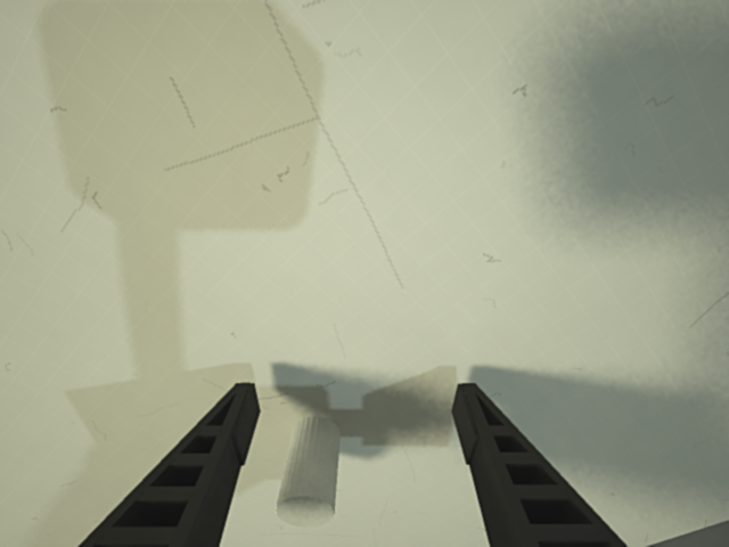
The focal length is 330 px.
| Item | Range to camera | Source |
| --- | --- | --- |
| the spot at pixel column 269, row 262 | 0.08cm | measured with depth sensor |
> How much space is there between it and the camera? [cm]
About 10cm, going by the photo. Is 0.08cm a typo?
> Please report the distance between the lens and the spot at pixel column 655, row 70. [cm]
roughly 7.6cm
